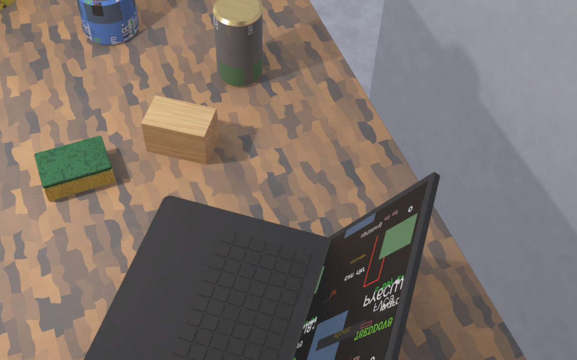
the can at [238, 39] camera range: 101.9 centimeters
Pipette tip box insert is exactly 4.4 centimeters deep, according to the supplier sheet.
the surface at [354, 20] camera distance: 233 centimeters
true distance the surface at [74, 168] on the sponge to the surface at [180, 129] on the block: 14.1 centimeters
